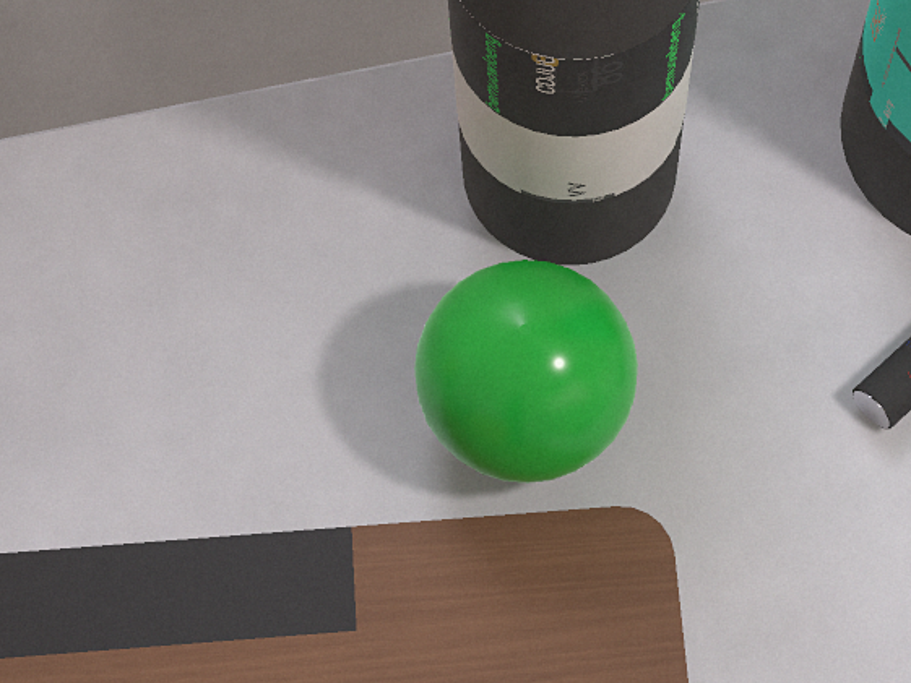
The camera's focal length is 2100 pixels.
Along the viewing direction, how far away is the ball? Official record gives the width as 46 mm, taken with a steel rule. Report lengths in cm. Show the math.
Real span ≈ 4.6 cm (your figure)
Edges: (447, 448), (603, 292)
Apparent span = √((603 - 447)² + (448 - 292)²) = 221 px
Distance from the camera = focal length · real span / apparent span = 2100 · 4.6 / 221 = 43.7 cm
